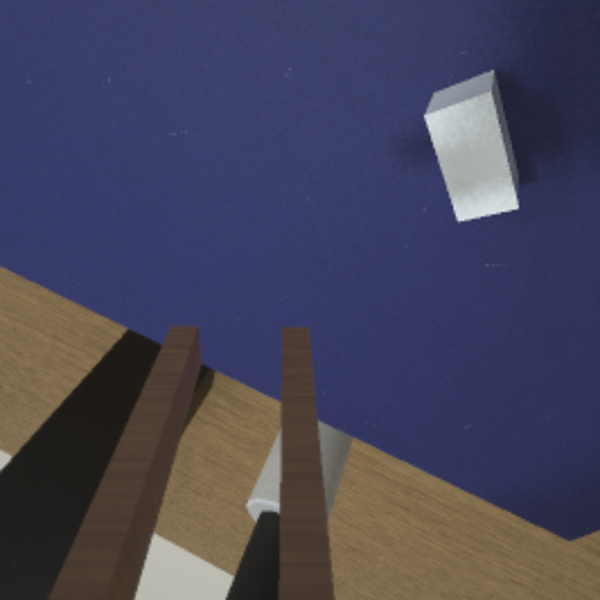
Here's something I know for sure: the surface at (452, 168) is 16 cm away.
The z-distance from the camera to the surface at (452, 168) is 16 cm.
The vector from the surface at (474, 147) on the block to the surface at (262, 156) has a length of 10.1 cm.
